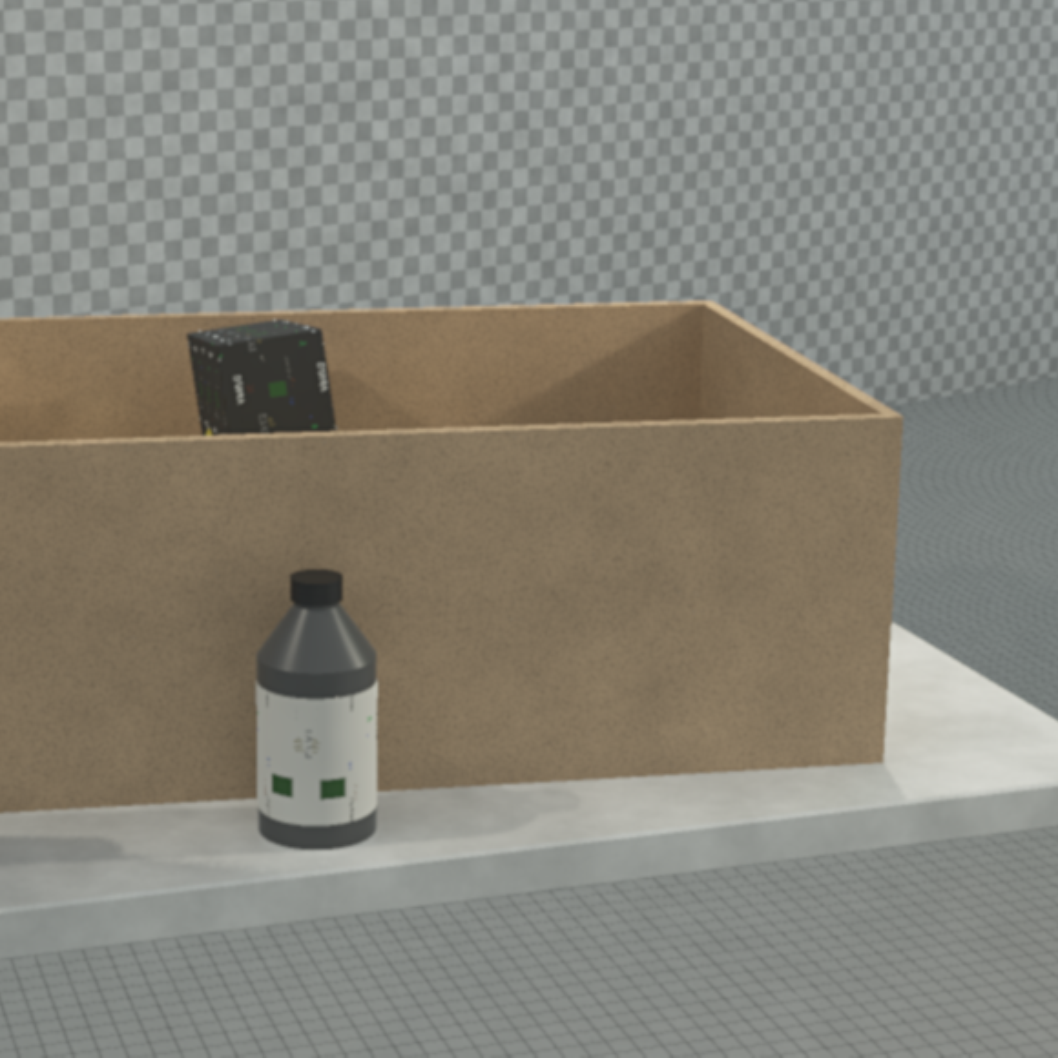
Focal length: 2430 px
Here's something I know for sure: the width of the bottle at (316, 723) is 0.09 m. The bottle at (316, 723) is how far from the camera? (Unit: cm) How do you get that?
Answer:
Actual size = 9.0 cm (as stated)
Edges: (258, 709), (376, 709)
Apparent size = 376 - 258 = 118 px
Distance = focal length × actual size / apparent size = 2430 × 9.0 / 118 = 185.3 cm
